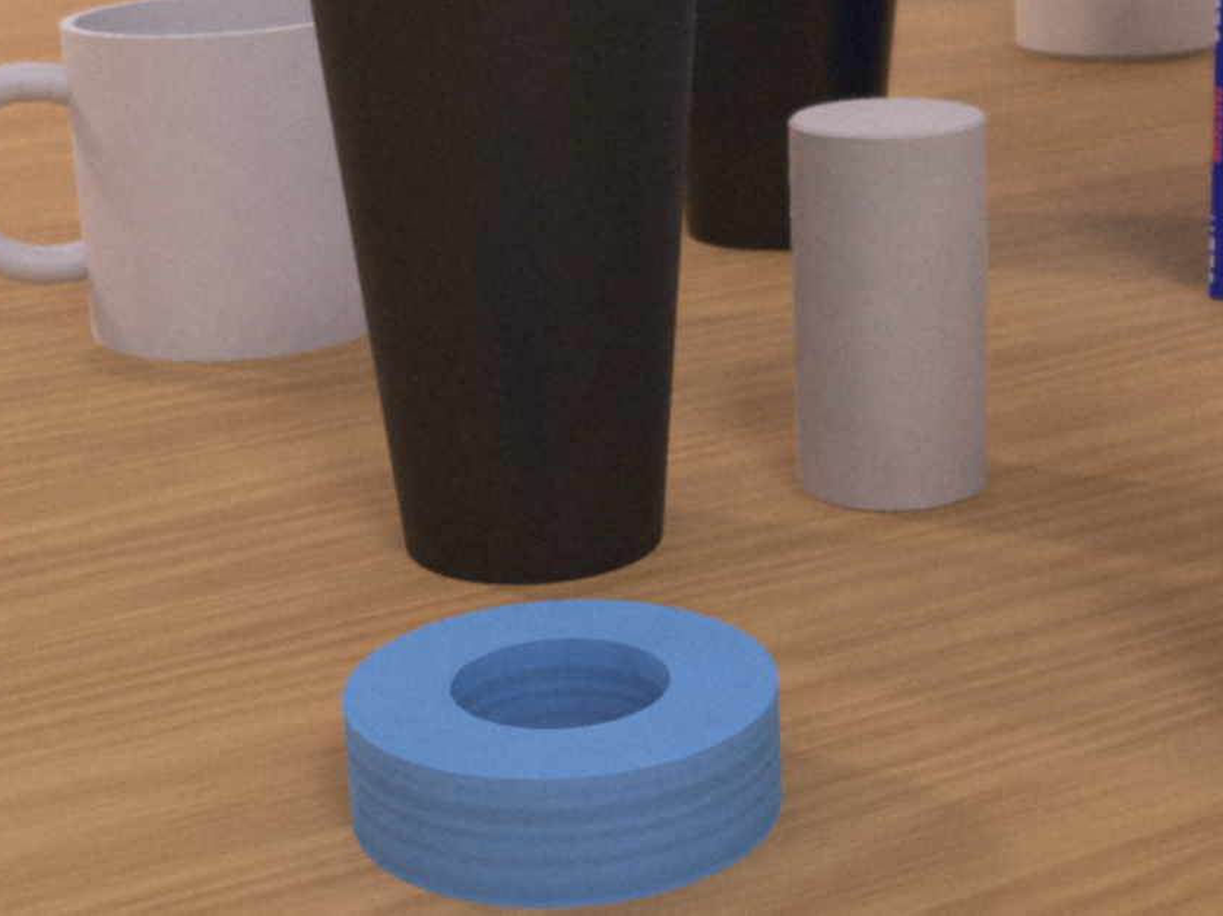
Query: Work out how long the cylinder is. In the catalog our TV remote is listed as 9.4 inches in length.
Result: About 3.1 inches
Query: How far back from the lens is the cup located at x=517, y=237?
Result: About 16.4 inches
